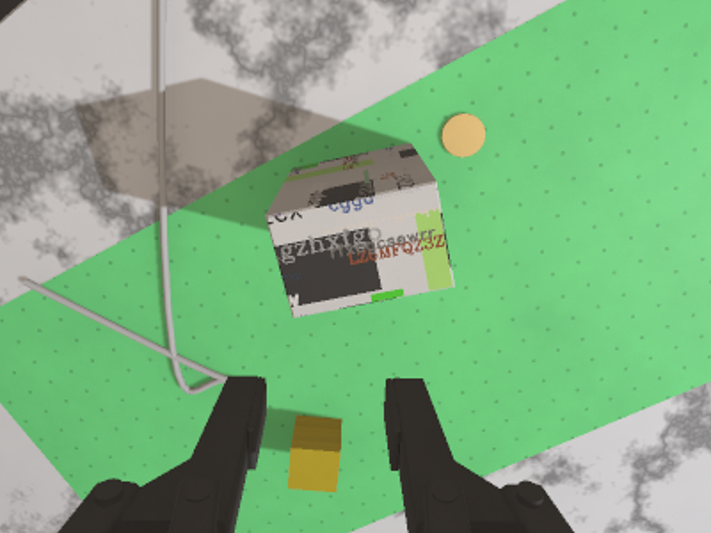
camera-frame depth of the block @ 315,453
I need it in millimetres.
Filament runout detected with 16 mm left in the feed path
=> 326 mm.
